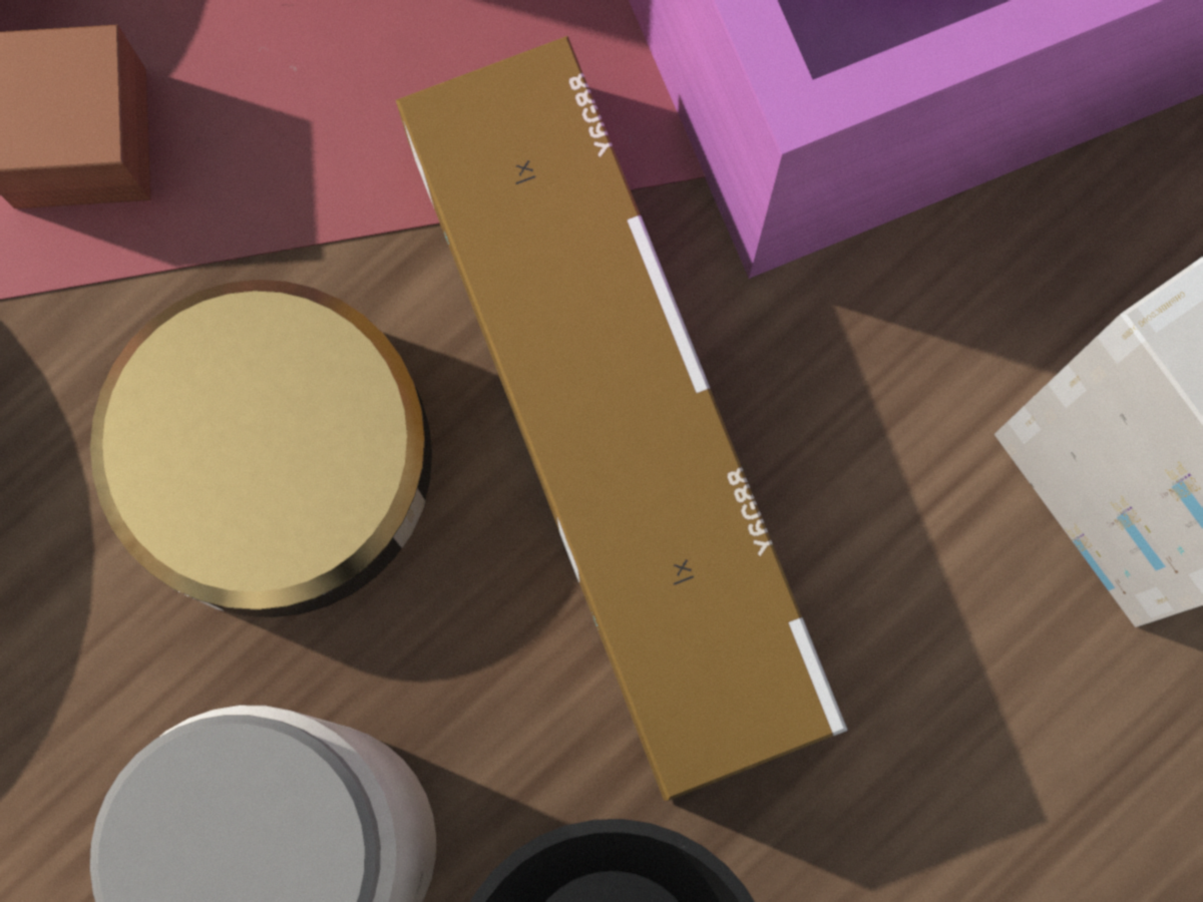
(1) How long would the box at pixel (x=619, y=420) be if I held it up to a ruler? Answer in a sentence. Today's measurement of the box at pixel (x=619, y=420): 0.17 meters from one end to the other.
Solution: No need to estimate: it's 0.17 meters.
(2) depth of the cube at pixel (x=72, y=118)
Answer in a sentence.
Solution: The camera is 0.522 meters from the cube at pixel (x=72, y=118).
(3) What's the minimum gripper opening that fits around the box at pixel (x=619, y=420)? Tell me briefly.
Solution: 0.043 meters wide.
